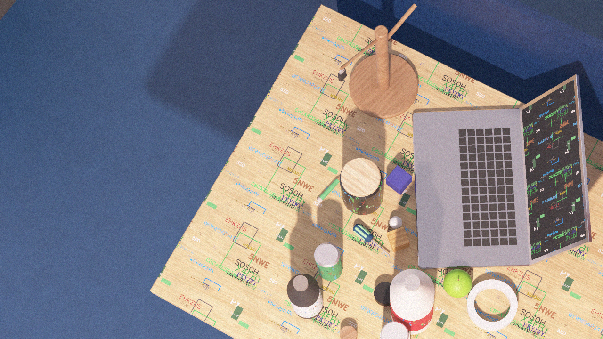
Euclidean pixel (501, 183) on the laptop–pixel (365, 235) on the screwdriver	0.32 meters.
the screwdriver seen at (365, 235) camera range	2.92 meters.
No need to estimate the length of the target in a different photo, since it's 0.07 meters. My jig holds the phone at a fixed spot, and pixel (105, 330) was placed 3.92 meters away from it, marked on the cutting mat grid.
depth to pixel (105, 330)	3.92 meters.
